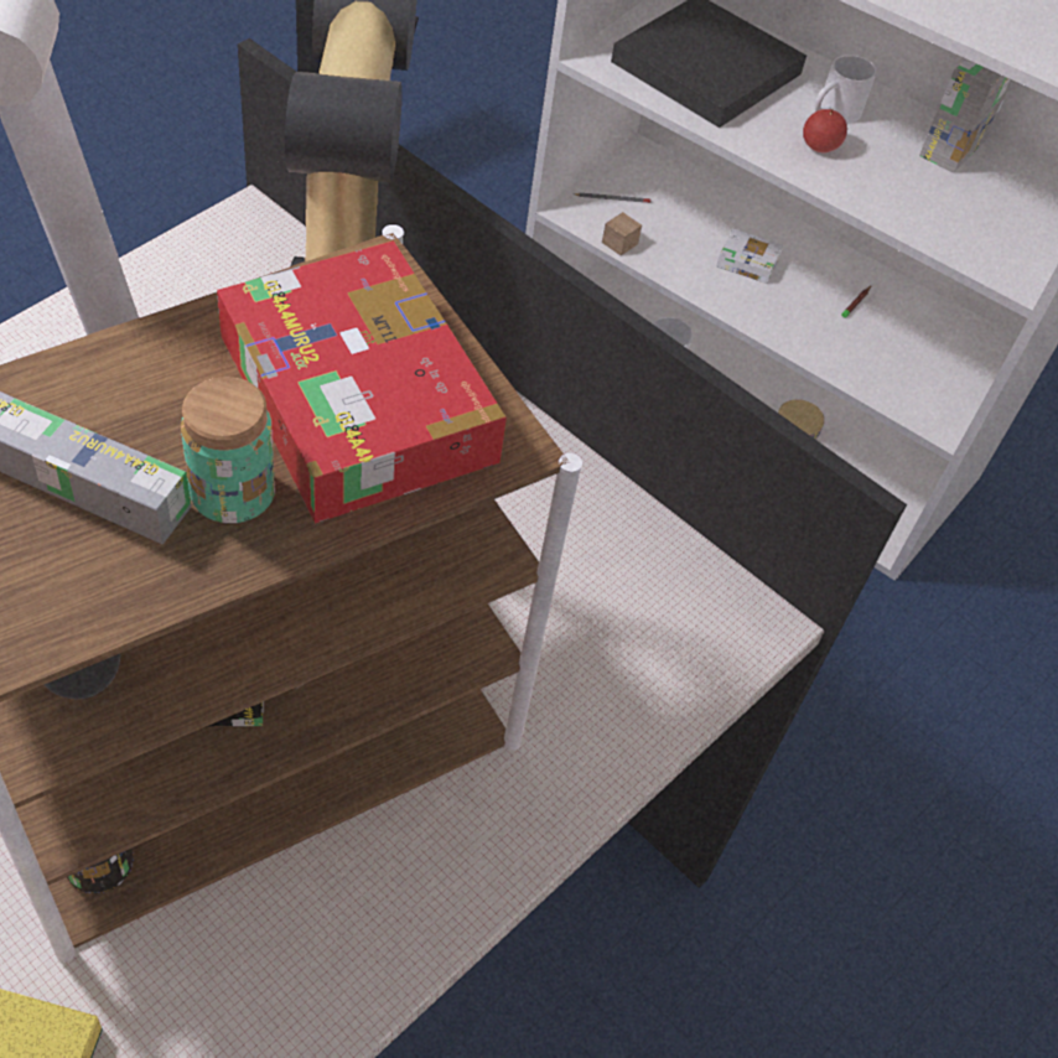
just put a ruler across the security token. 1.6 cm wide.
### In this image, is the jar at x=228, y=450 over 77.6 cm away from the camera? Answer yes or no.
Yes.

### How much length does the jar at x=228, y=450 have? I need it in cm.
Approximately 10.7 cm.

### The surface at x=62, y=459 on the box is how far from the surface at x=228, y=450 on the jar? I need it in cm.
Approximately 13.3 cm.

